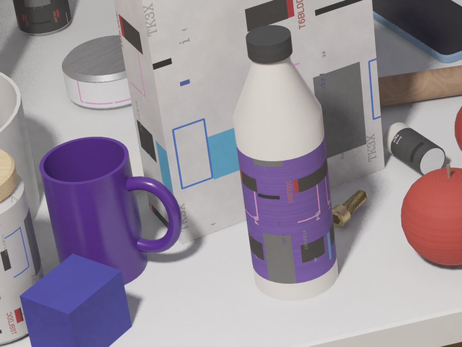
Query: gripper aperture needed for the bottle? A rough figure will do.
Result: Measured across, the bottle comes to 6 cm.
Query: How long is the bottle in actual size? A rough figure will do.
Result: The longest visible dimension of the bottle is 20 cm.
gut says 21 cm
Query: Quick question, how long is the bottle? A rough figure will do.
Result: Along its longest axis, the bottle measures 20 cm.
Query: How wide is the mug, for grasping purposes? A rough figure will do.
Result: Measured across, the mug comes to 9 cm.
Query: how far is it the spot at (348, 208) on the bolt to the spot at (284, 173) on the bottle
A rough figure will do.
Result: The distance from the spot at (348, 208) on the bolt to the spot at (284, 173) on the bottle is 14 cm.
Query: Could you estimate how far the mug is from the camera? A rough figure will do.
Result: The camera sees the mug at a depth of 109 cm.
